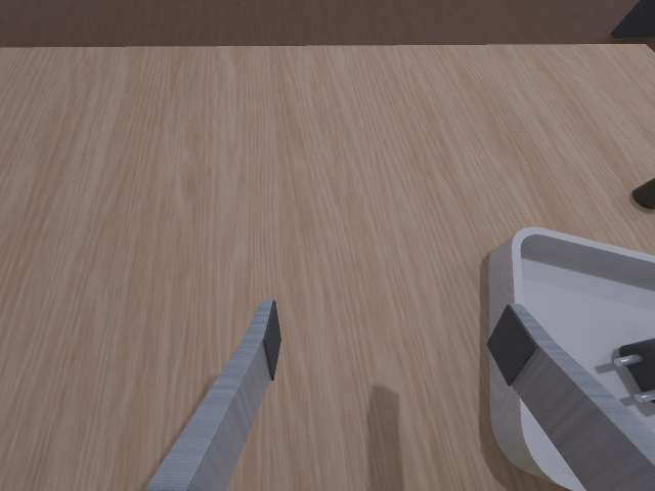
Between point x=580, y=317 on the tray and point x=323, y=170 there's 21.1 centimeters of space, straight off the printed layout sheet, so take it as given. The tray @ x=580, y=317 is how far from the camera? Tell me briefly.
19 centimeters.
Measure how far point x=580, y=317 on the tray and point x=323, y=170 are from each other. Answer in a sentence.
I get 21.1 centimeters.
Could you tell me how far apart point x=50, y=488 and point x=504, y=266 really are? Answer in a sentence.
I get 27.5 centimeters.
